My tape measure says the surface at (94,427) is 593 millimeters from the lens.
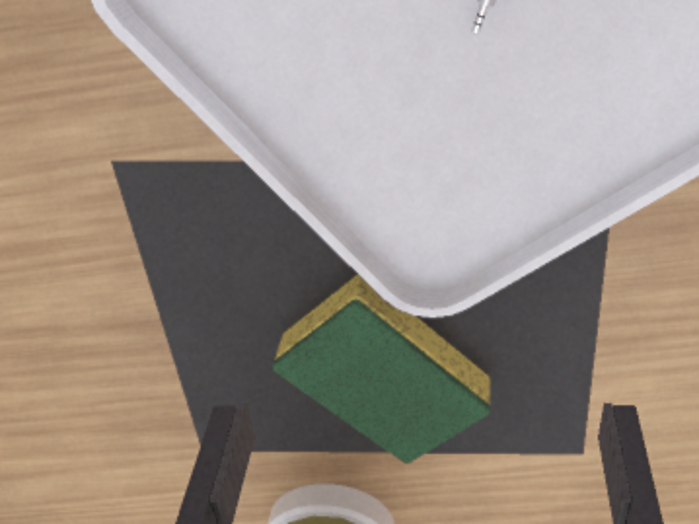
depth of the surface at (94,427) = 593 millimeters
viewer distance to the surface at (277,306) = 500 millimeters
